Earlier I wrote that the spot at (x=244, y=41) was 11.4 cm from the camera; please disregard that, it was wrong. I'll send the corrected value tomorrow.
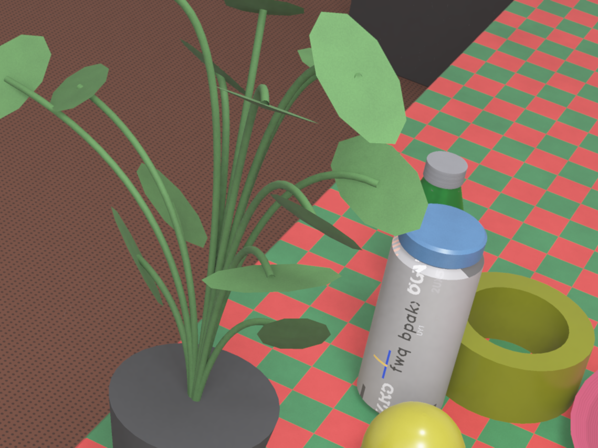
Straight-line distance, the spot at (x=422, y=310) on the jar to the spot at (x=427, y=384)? 6.3 cm
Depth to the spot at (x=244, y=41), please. 313.7 cm
